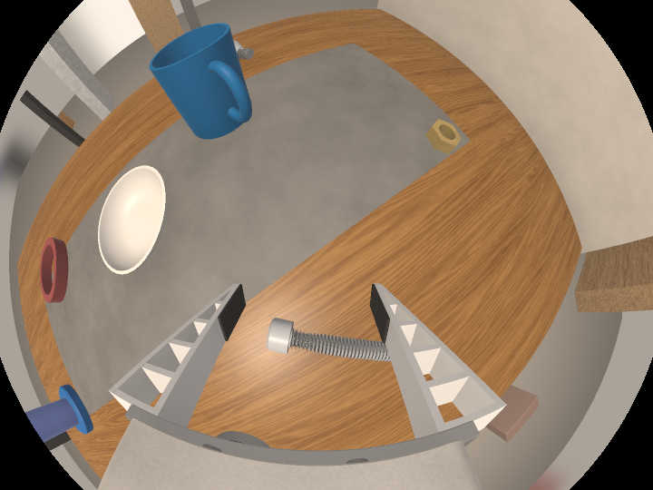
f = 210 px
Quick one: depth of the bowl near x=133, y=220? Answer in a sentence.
The camera sees the bowl near x=133, y=220 at a depth of 15.6 centimeters.
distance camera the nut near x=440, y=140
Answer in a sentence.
The depth of the nut near x=440, y=140 is 17.6 centimeters.
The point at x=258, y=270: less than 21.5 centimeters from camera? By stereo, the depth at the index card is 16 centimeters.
Yep
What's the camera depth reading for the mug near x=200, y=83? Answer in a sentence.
Relative to the camera, the mug near x=200, y=83 sits at a depth of 11.2 centimeters.
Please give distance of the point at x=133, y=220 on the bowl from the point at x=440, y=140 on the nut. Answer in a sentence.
Measured in 3D, the distance from the point at x=133, y=220 on the bowl to the point at x=440, y=140 on the nut is 32.2 centimeters.
